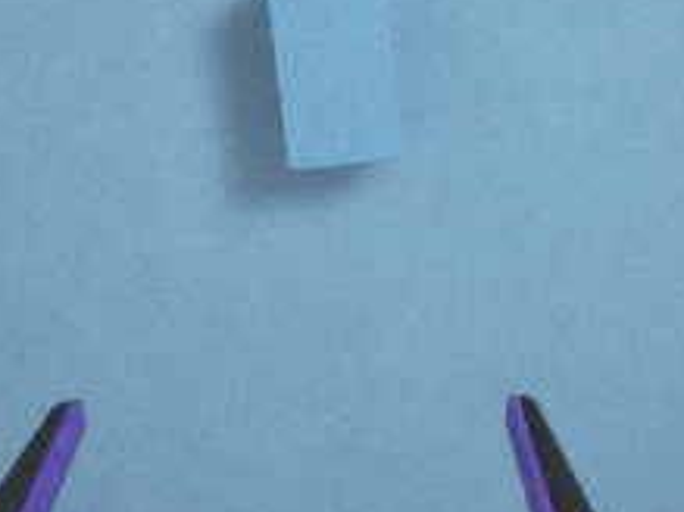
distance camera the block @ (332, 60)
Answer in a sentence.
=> The camera is separated from the block @ (332, 60) by 0.3m.
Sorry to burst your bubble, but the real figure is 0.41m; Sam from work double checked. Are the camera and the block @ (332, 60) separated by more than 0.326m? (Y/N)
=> Y
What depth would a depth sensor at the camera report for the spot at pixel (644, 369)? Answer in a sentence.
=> Relative to the camera, the spot at pixel (644, 369) sits at a depth of 0.528m.
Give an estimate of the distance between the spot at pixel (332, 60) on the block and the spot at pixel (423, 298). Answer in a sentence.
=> The direct distance between the spot at pixel (332, 60) on the block and the spot at pixel (423, 298) works out to 0.192m.
